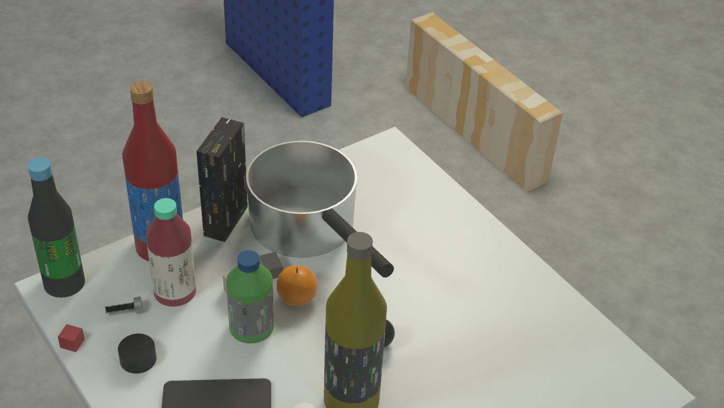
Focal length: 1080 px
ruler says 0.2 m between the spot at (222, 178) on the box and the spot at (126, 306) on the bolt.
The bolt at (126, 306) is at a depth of 1.3 m.
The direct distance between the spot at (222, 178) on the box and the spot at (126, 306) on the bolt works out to 0.2 m.
